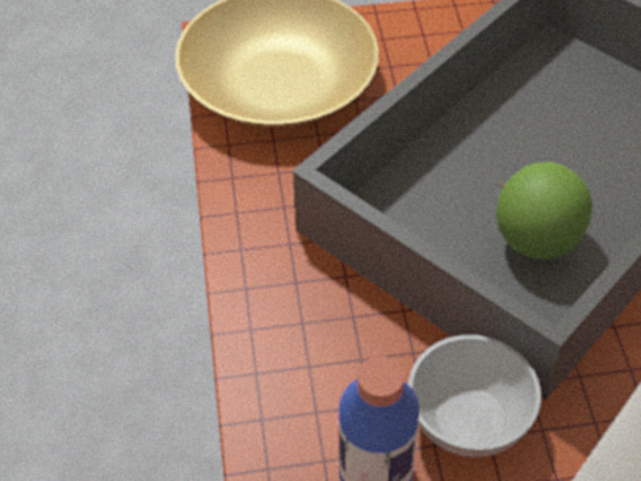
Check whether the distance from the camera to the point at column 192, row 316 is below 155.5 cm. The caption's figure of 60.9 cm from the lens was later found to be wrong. No.
